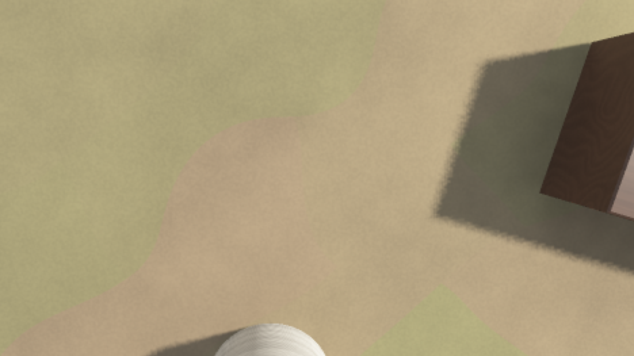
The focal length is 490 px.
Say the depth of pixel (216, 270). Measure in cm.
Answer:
12.6 cm.
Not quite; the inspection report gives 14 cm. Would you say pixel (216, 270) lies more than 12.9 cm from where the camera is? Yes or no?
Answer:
Yes.
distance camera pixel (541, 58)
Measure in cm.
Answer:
14 cm.
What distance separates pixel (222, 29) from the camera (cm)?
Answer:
13.2 cm.
